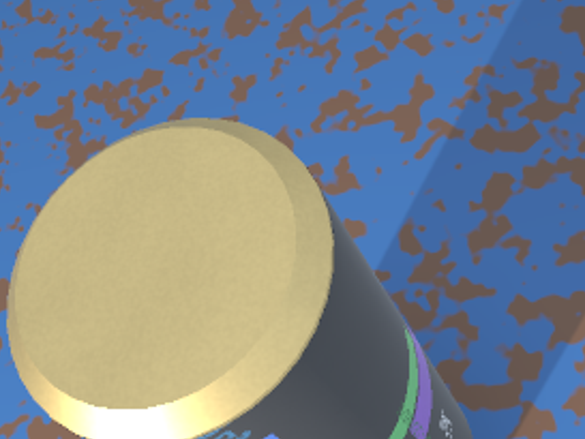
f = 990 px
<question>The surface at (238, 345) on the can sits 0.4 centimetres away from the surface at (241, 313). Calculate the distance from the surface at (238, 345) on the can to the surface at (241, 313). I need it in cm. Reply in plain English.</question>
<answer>Measured point to point, the surface at (238, 345) on the can and the surface at (241, 313) are 0.4 centimetres apart.</answer>
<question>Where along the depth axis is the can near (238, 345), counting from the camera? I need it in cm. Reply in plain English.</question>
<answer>The range from the camera to the can near (238, 345) is 11.5 centimetres.</answer>
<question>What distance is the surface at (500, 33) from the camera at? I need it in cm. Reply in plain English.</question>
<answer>The camera is separated from the surface at (500, 33) by 26.3 centimetres.</answer>
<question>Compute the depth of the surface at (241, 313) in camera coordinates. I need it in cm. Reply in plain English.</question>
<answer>The distance between the lens and the surface at (241, 313) is 11.7 centimetres.</answer>
